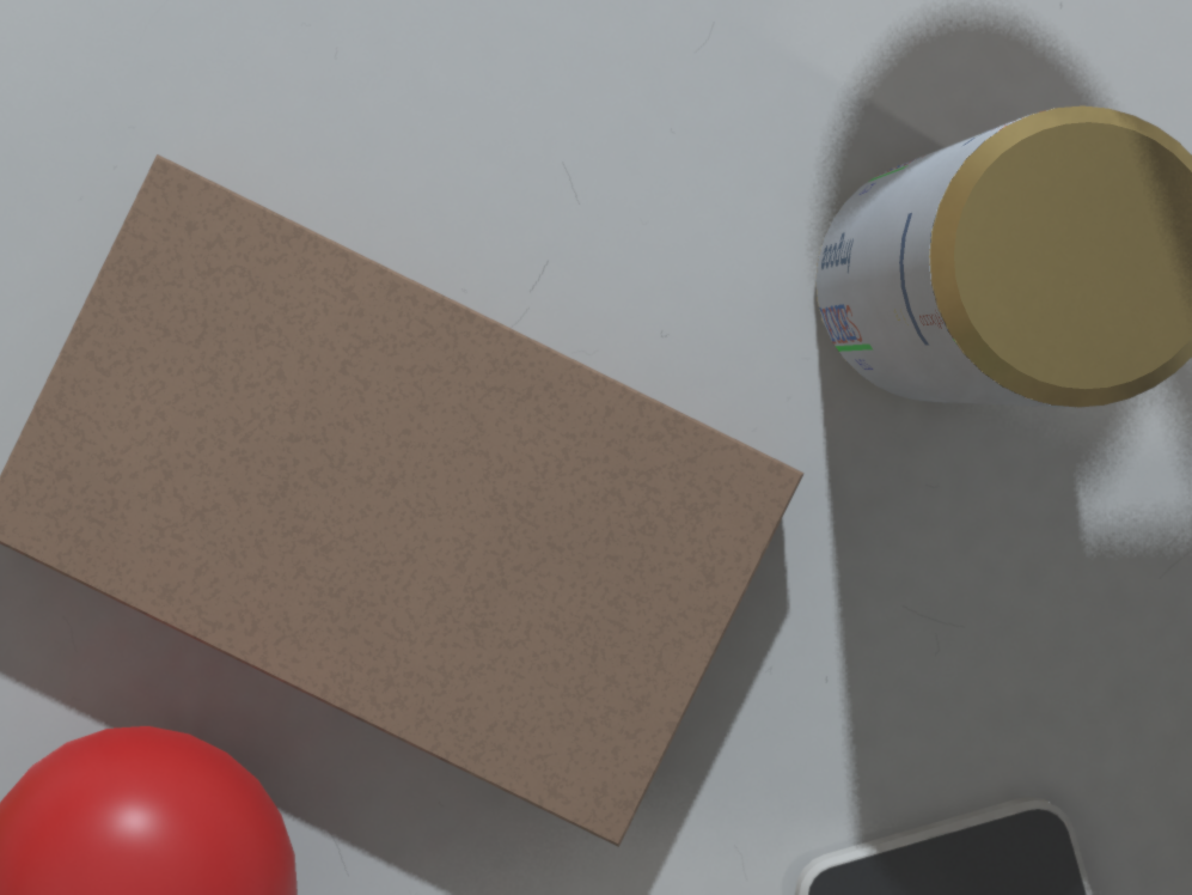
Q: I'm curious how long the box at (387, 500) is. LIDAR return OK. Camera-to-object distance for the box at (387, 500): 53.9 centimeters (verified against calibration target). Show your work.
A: Distance from the camera = 53.9 cm (given)
Edge pixels: (64, 342), (711, 659)
Apparent size = sqrt((711 - 64)^2 + (659 - 342)^2) = 720 px
Focal length: about 2100 px
Physical size = distance from the camera * apparent size / focal length = 53.9 * 720 / 2100 = 18.5 cm
